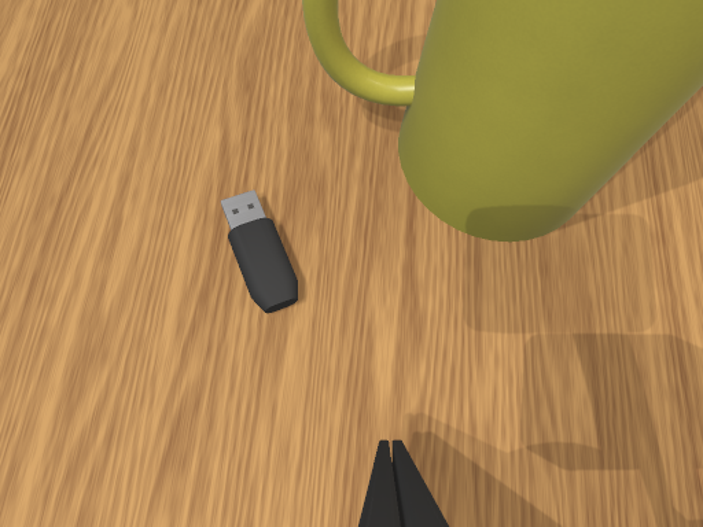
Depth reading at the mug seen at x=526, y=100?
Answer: Approximately 5.4in.
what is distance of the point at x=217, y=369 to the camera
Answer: That's 6.9in.
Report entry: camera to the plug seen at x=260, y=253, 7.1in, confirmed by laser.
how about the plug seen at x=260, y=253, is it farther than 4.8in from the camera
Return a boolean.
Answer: true
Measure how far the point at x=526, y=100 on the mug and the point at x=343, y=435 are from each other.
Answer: It comes to 4.2in.
